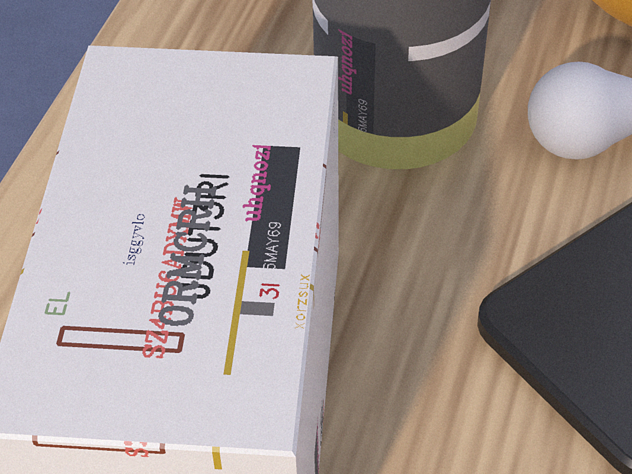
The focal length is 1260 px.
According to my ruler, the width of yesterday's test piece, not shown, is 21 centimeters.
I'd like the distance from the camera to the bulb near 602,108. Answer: 39.1 centimeters
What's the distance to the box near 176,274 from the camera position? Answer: 28.1 centimeters
